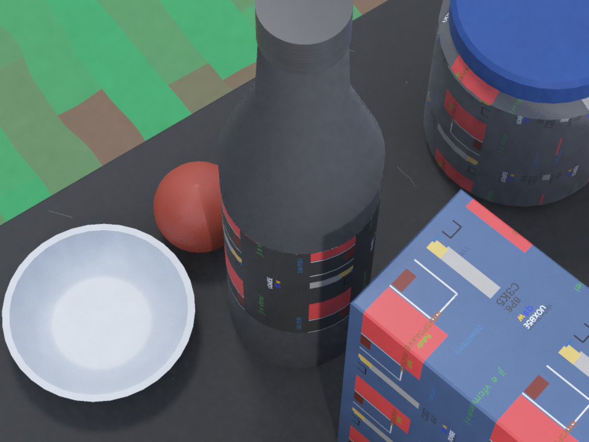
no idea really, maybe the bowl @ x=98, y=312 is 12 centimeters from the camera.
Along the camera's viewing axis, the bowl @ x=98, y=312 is 67.3 centimeters out.
